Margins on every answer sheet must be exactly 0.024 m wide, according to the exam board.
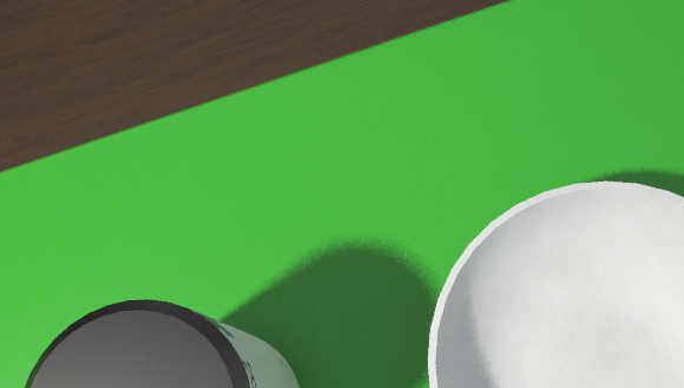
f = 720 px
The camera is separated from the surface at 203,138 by 0.364 m.
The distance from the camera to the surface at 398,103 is 0.359 m.
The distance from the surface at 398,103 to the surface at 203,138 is 0.099 m.
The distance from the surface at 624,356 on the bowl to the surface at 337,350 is 0.129 m.
